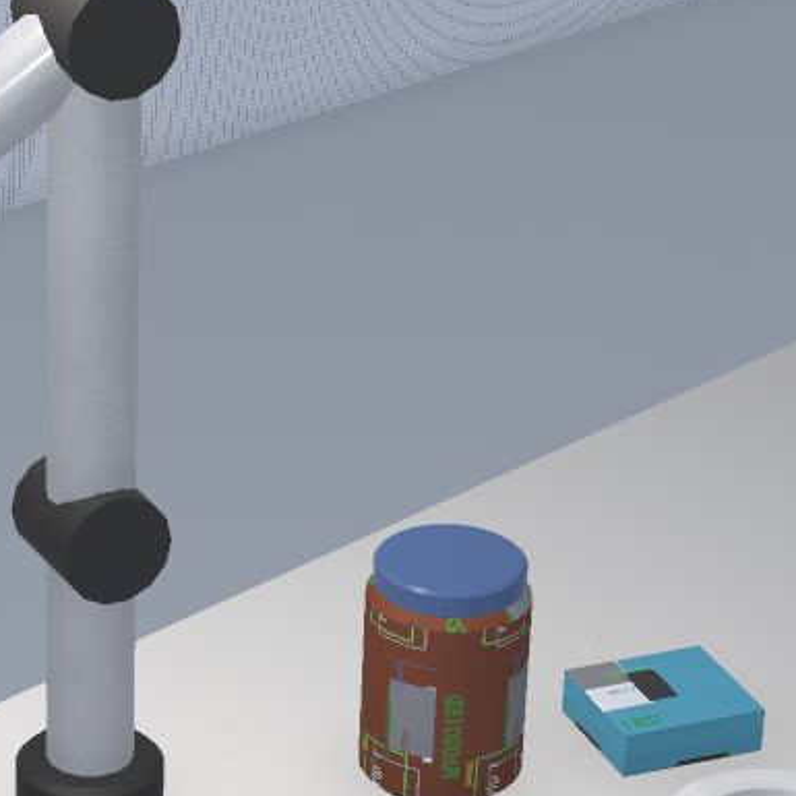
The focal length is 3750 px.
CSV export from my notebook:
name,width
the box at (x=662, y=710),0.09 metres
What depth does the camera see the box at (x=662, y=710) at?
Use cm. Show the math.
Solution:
Real span ≈ 9.0 cm (given)
Opposite edges: (578, 726), (747, 694)
Span in the image = √((747 - 578)² + (726 - 694)²) = 172 px
Distance from the camera = focal length · real span / span in the image = 3750 · 9.0 / 172 = 196.2 cm
